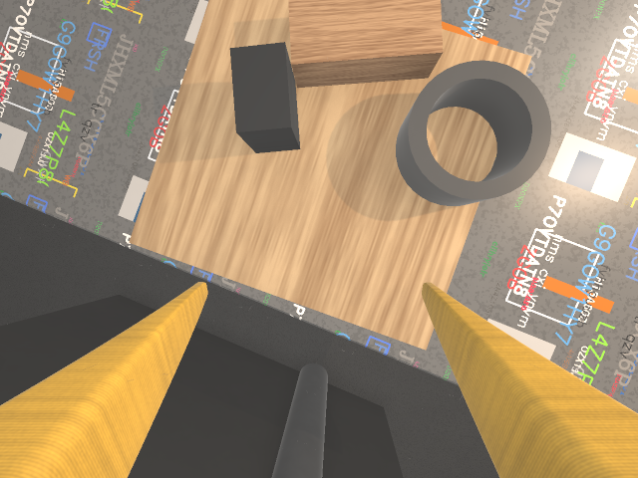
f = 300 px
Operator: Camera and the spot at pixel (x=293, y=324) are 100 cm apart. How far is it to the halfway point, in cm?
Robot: 50
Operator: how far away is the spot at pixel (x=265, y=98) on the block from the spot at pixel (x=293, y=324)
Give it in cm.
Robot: 85.8
